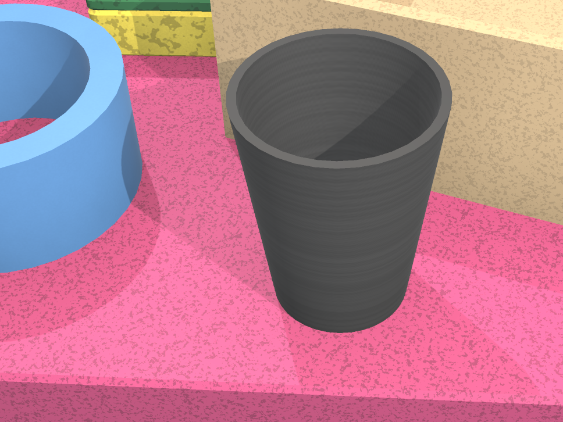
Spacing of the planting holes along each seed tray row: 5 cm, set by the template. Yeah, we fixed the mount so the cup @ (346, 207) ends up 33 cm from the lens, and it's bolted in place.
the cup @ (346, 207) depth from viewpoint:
33 cm.
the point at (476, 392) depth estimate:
37 cm.
